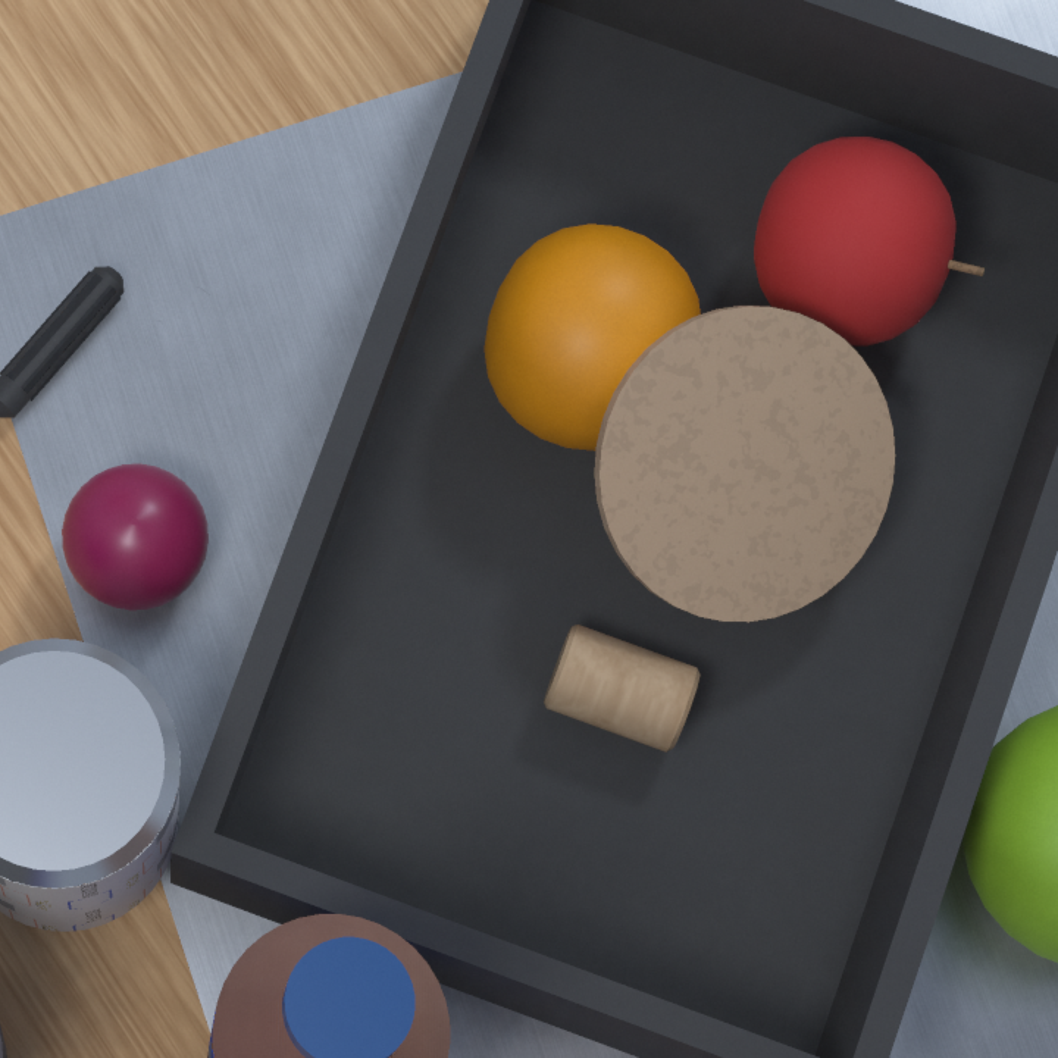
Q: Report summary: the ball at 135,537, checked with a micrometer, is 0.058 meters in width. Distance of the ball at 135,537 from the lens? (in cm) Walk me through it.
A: Physical size = 5.8 cm (your figure)
Edge pixels: (62, 537), (207, 537)
Apparent size = 207 - 62 = 145 px
Focal length ~ 3820 px
Distance = focal length * physical size / apparent size = 3820 * 5.8 / 145 = 152.8 cm
